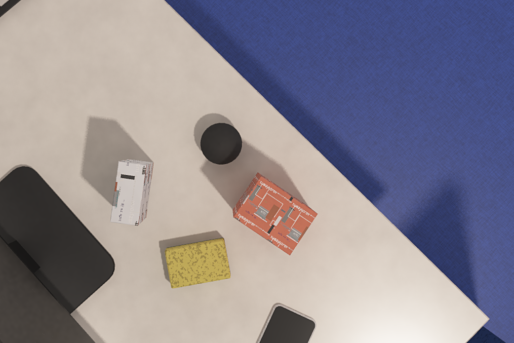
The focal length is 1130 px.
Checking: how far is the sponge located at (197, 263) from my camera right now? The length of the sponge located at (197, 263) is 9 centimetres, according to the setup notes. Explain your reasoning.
Real size ~ 9.0 cm (as stated)
Edge pixels: (167, 268), (227, 257)
Size in pixels = sqrt((227 - 167)**2 + (268 - 257)**2) = 61 px
Distance from the camera = focal length * real size / size in pixels = 1130 * 9.0 / 61 = 166.7 cm
